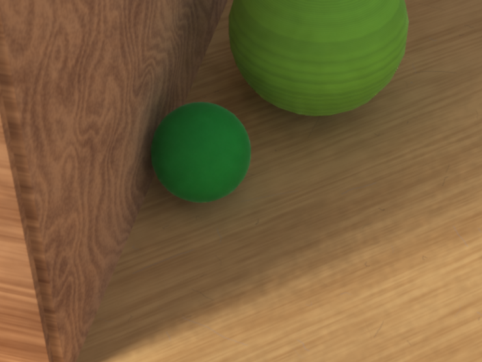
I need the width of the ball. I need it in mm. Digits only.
42
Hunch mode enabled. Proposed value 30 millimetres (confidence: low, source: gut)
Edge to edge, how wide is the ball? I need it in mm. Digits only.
42
